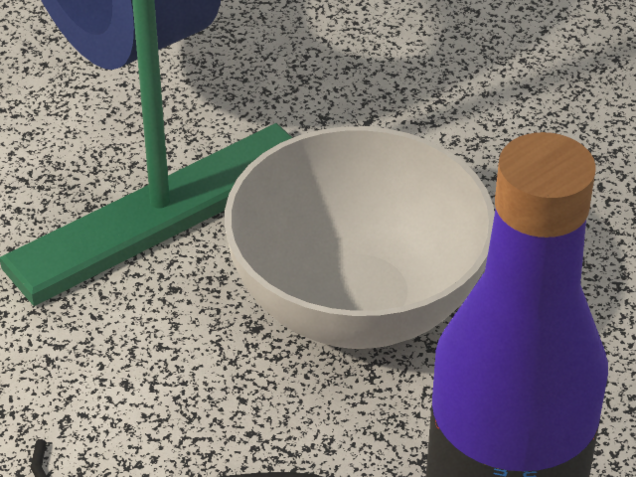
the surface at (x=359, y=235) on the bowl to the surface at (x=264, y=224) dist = 4.9 centimeters.
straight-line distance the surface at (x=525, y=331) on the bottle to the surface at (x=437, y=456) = 7.8 centimeters.
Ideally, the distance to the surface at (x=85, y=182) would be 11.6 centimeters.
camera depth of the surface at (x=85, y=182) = 88 centimeters.
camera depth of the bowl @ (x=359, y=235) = 84.5 centimeters.
